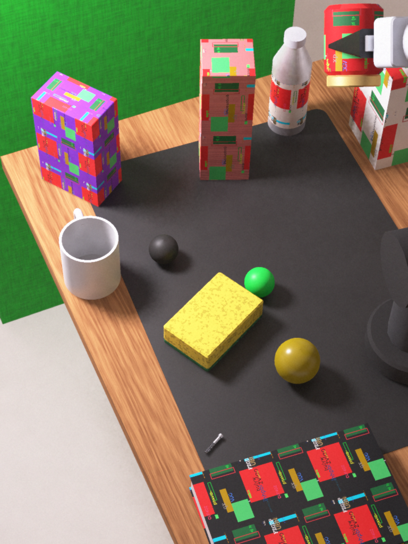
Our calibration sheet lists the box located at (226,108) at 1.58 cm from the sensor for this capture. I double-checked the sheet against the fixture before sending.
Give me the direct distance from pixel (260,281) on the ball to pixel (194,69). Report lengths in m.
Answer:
Estimated: 0.68 meters.
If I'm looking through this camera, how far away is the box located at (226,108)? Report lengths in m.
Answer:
That 1.58 cm doesn't fit this picture. I'd estimate 1.58 meters.
